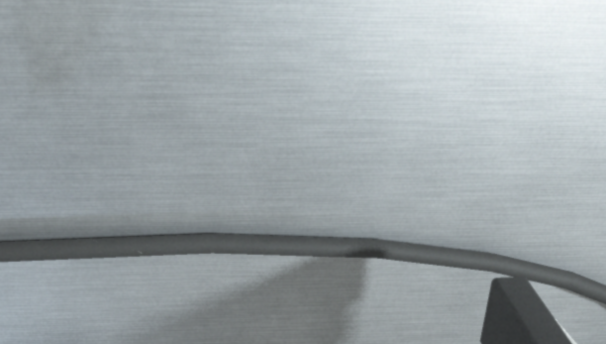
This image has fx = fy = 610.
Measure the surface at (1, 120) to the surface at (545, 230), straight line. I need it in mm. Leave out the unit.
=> 124
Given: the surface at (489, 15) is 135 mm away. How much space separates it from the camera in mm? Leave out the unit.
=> 135
